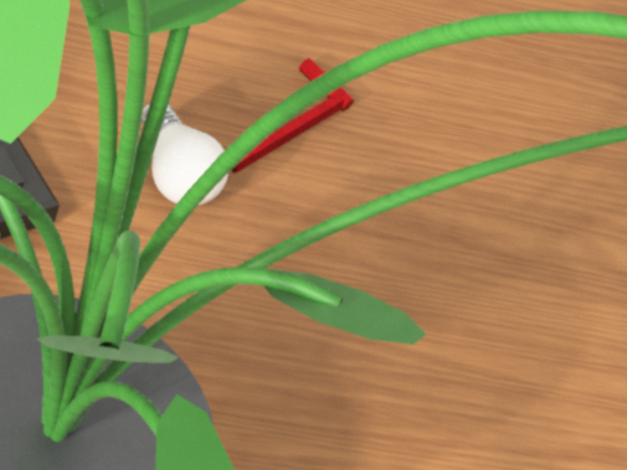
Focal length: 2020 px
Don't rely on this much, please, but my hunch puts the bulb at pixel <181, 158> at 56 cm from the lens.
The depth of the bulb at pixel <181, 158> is 69 cm.
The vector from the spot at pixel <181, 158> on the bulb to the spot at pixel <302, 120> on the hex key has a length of 7 cm.
